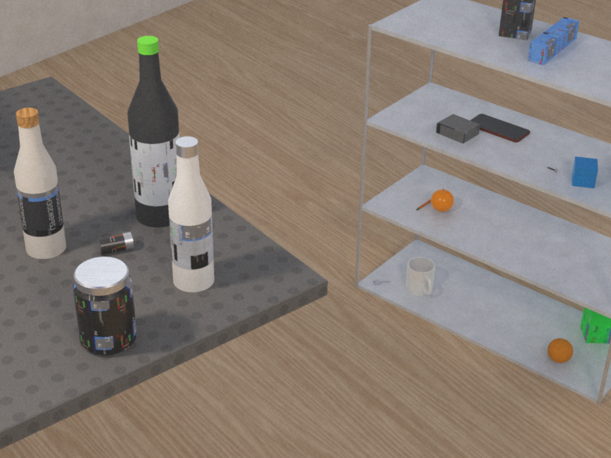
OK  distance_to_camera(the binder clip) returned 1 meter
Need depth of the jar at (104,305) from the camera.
1.37 meters
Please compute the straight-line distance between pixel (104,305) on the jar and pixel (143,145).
0.32 meters
